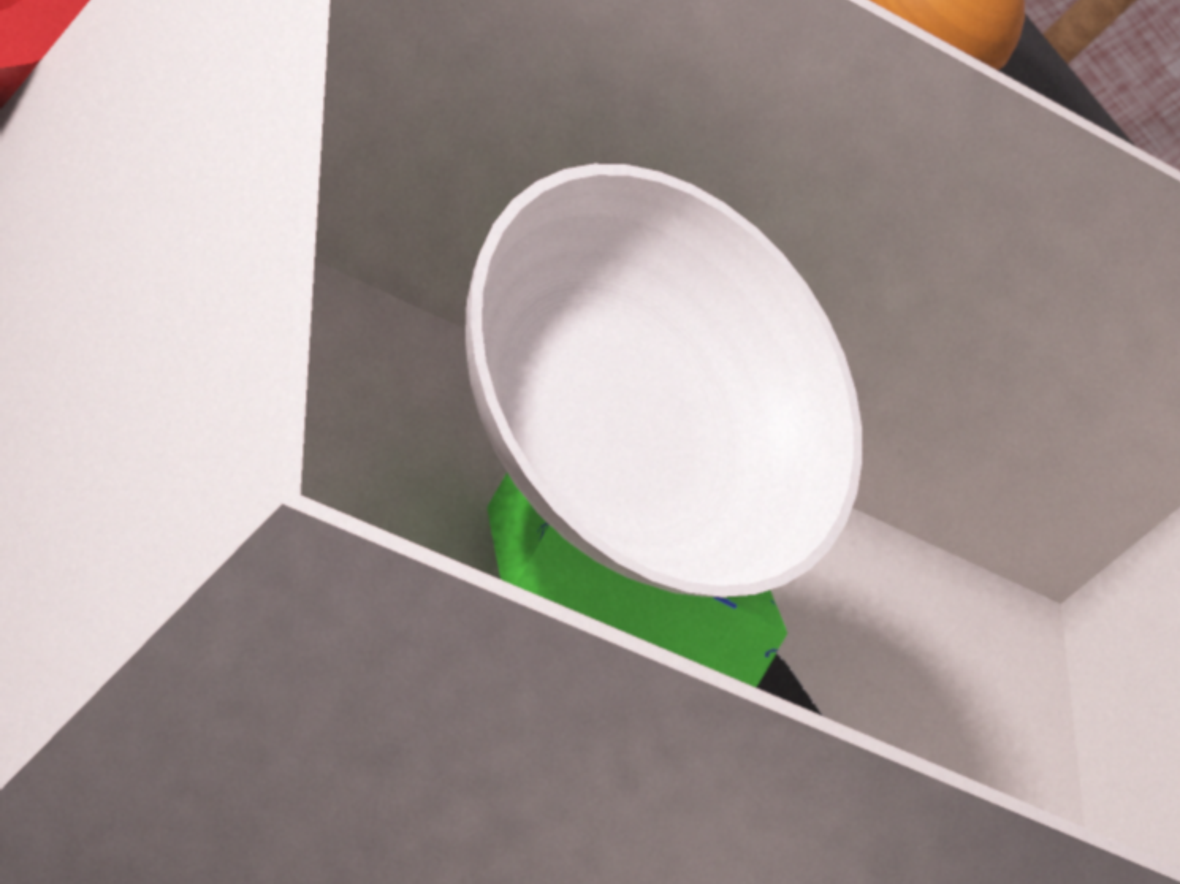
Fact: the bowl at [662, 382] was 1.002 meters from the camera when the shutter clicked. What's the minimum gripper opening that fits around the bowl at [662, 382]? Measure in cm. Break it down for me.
Distance: about 100.2 cm (from the question)
Edge pixels: (497, 221), (826, 550)
Size in the image = sqrt((826 - 497)^2 + (550 - 221)^2) = 465 px
Focal length: about 3830 px
Real size = distance * size in the image / focal length = 100.2 * 465 / 3830 = 12.2 cm
